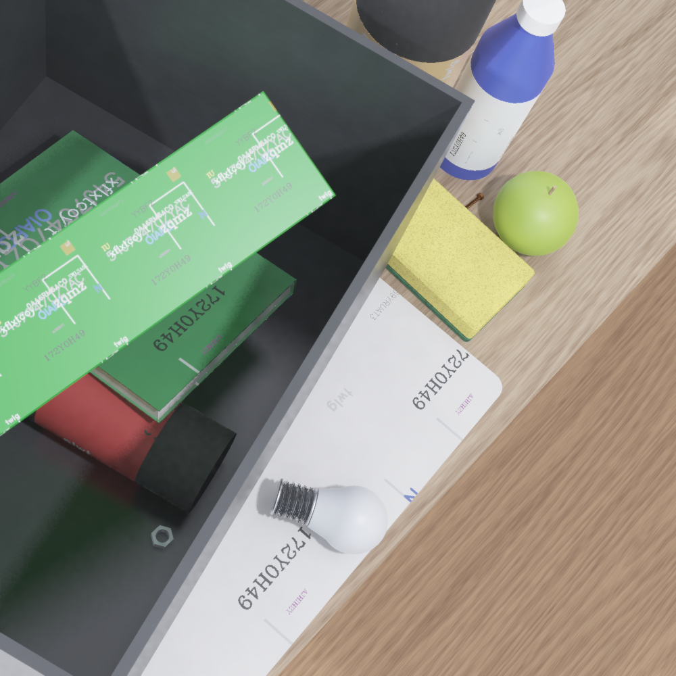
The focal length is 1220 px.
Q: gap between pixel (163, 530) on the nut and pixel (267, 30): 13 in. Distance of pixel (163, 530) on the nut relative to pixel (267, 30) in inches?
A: 13 in
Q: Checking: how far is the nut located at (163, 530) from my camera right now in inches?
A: 31.7 in
